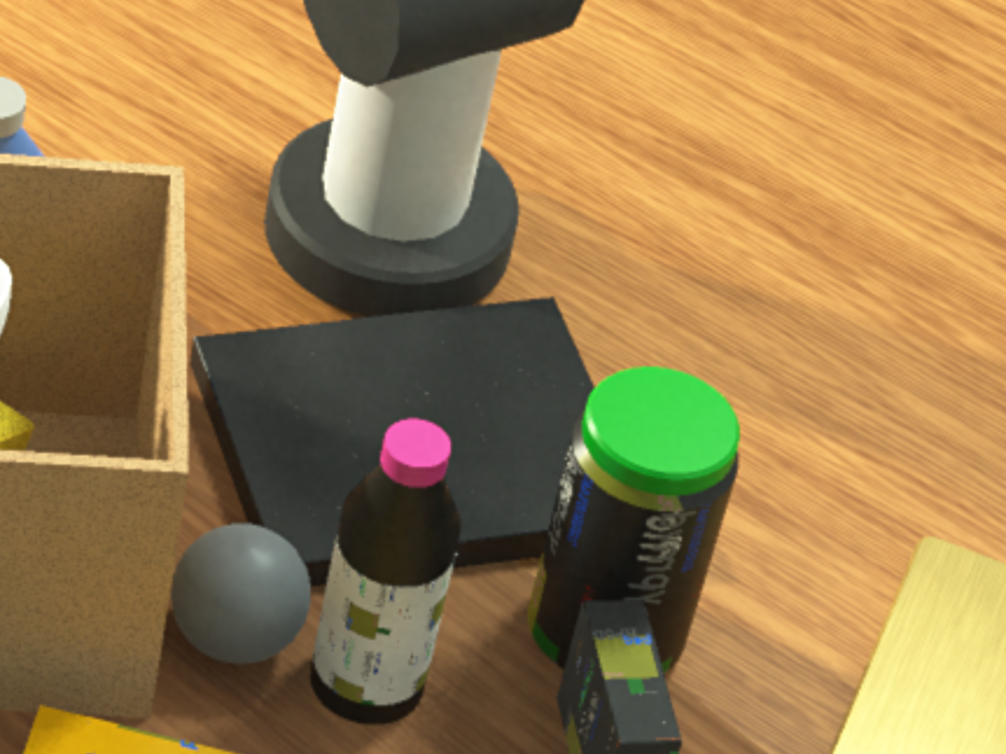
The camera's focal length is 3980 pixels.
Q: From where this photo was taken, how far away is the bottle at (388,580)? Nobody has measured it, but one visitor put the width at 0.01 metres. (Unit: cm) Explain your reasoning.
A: Physical size ≈ 5.4 cm
Endpoints: (331, 560), (446, 583)
Size in the image = √((446 - 331)² + (583 - 560)²) = 117 px
Depth = focal length · physical size / size in the image = 3980 · 5.4 / 117 = 183.7 cm
